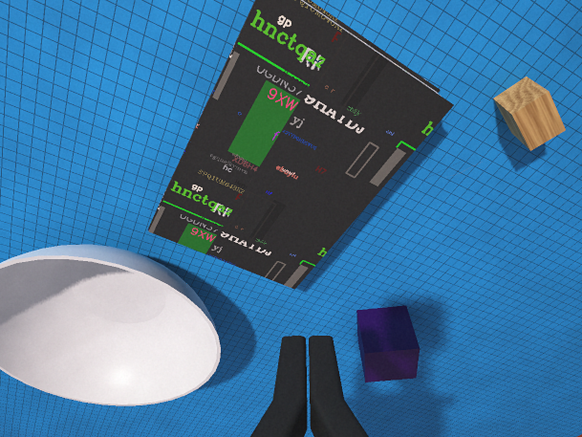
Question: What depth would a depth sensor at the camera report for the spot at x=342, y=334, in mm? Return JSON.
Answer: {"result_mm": 393}

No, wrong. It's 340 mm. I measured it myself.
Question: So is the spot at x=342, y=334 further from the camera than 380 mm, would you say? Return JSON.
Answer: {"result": false}

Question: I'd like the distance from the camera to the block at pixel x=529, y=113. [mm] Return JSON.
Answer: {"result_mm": 195}

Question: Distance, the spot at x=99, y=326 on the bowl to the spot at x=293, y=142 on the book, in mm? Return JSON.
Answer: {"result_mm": 235}

